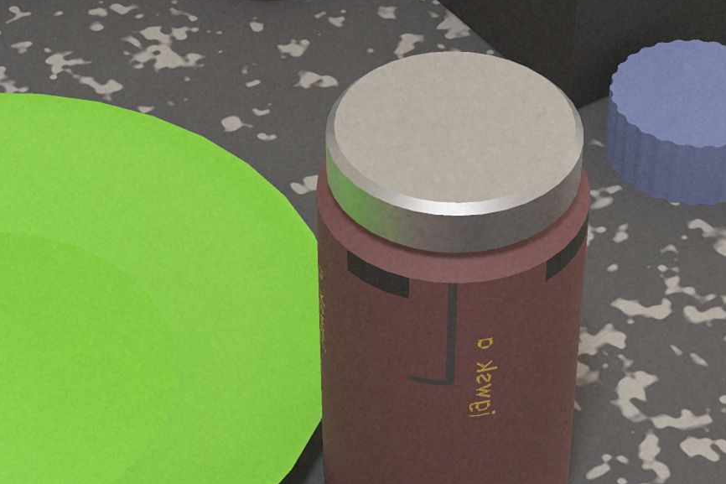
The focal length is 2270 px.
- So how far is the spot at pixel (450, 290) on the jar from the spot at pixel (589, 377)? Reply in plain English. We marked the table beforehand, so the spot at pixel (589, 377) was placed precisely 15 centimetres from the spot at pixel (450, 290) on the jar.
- I'll go with the given 15 centimetres.
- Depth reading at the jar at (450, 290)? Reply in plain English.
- The depth is 58 centimetres.
